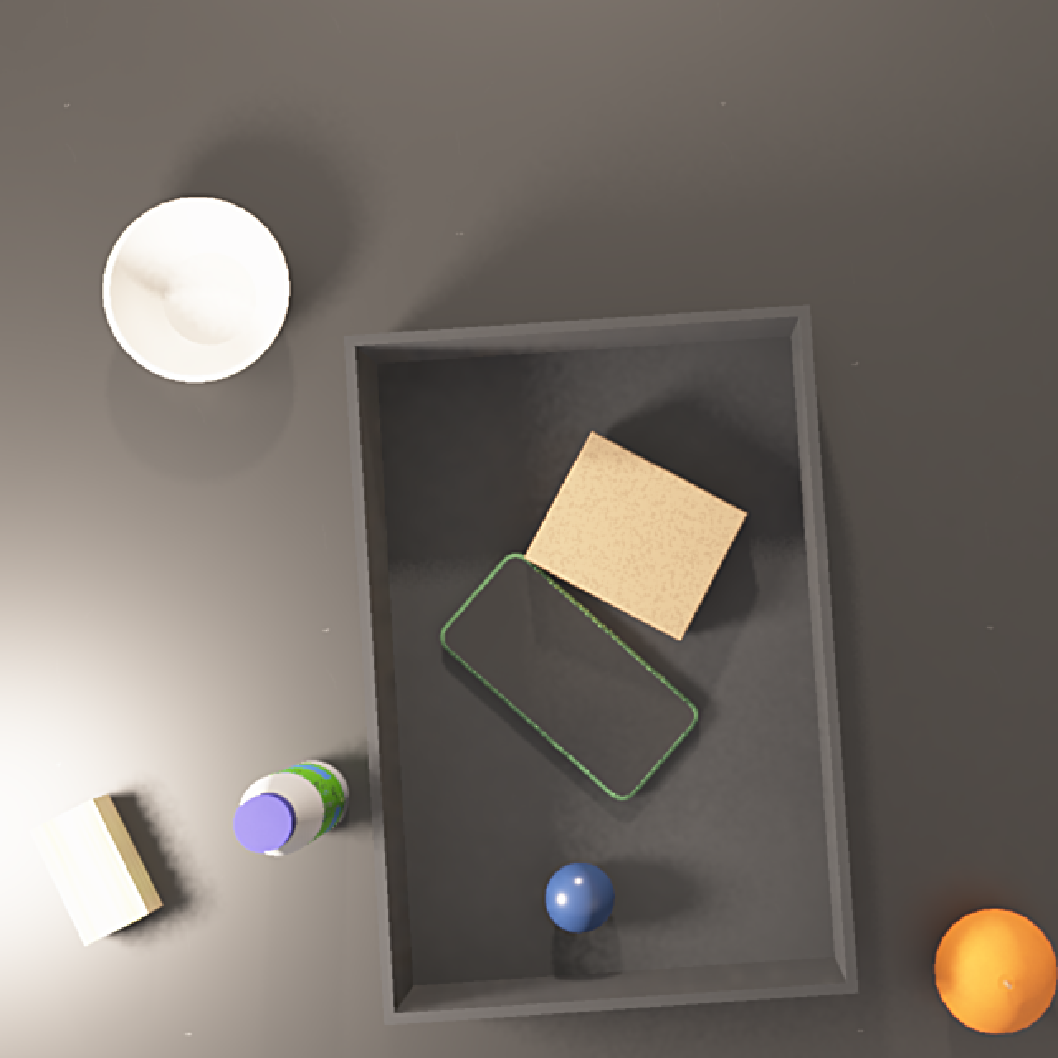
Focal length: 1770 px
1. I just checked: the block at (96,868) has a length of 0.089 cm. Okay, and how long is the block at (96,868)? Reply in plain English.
Roughly 7.3 cm. The 0.089 cm figure must have the wrong number or unit.
